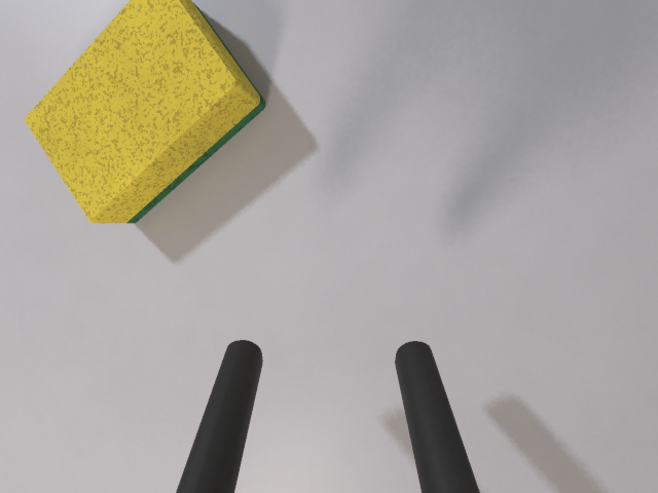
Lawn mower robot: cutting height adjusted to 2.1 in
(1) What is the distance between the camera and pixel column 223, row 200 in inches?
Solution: Looks like 7.2 in.
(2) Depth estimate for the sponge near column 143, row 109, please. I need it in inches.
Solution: About 6.2 in from the camera.
